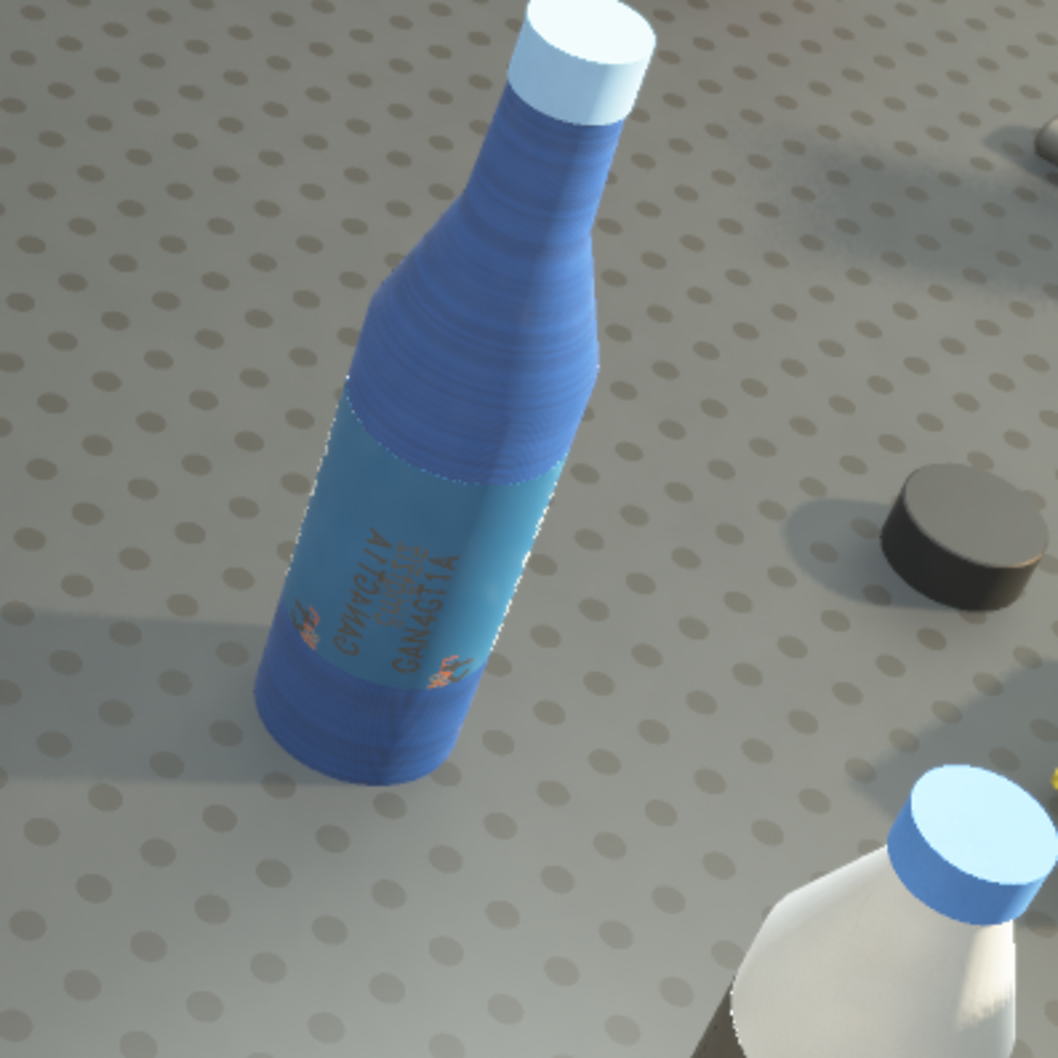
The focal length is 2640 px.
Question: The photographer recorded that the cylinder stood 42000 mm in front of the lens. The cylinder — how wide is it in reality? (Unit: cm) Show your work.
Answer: 42000 mm can't be right, so I'll go by the picture.
Distance from the camera ≈ 83.4 cm
Endpoints: (897, 504), (1033, 572)
Size in the image = sqrt((1033 - 897)^2 + (572 - 504)^2) = 152 px
True size = distance from the camera * size in the image / focal length = 83.4 * 152 / 2640 = 4.8 cm
